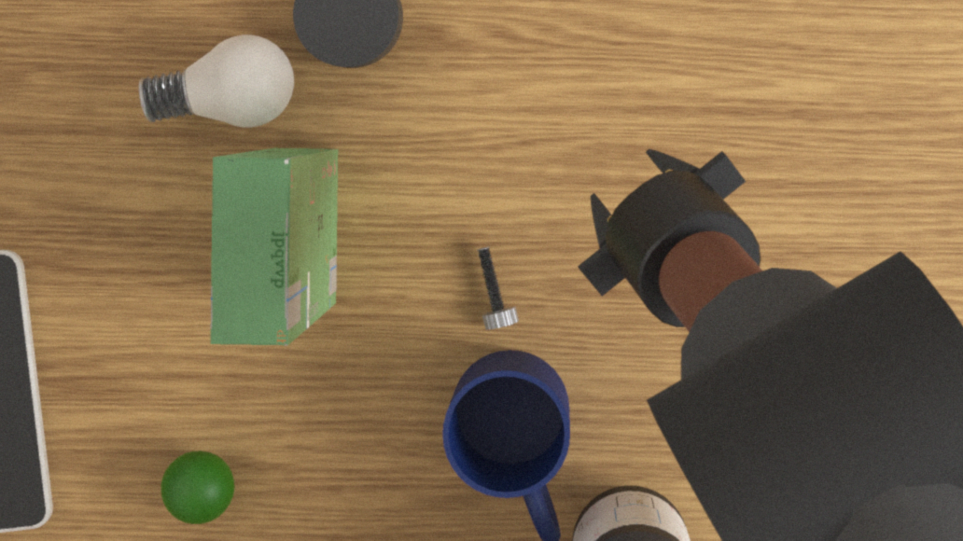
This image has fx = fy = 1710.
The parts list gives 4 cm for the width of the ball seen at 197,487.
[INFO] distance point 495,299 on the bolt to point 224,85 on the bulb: 20 cm.
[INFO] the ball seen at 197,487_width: 4 cm.
